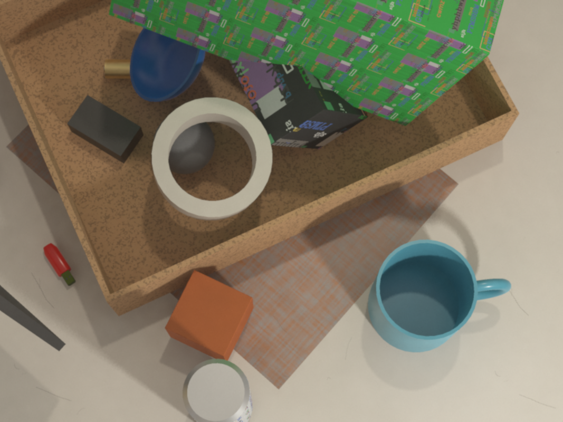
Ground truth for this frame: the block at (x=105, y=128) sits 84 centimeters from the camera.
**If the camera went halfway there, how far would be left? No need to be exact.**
42 centimeters

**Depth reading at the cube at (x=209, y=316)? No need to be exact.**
78 centimeters

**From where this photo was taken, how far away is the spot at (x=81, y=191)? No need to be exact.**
85 centimeters

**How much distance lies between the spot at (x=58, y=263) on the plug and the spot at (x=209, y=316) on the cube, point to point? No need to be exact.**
13 centimeters

